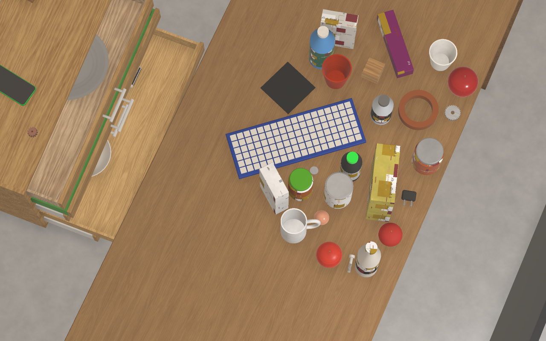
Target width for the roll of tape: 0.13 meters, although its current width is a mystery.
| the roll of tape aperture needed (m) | 0.11 |
